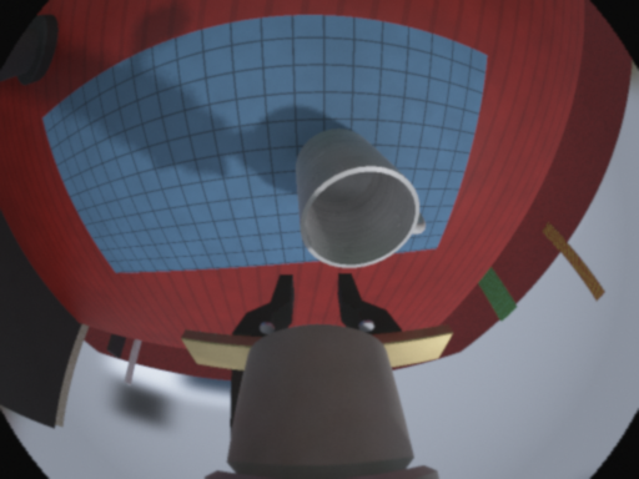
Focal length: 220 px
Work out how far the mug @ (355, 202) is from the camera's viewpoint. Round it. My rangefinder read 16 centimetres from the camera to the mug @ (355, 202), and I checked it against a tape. 16 centimetres
